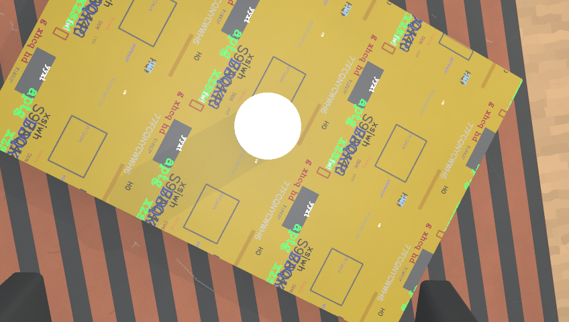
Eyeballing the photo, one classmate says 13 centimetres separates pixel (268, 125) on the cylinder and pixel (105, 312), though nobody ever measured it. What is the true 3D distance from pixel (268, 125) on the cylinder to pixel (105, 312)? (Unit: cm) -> 14 centimetres.
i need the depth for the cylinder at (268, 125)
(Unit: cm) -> 20 centimetres.
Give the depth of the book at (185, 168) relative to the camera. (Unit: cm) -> 24 centimetres.
